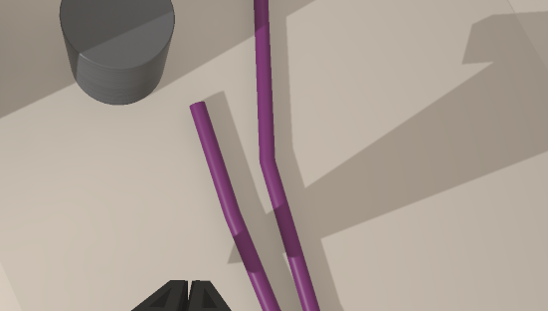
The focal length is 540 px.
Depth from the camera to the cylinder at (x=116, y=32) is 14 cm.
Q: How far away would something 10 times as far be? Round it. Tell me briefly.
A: That would be 140 cm.
